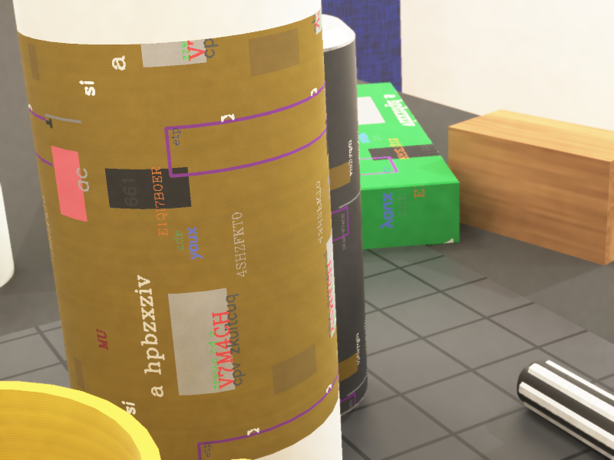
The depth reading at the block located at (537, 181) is 49.7 centimeters.
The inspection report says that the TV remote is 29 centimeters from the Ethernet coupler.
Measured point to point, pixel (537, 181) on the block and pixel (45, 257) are 24.1 centimeters apart.
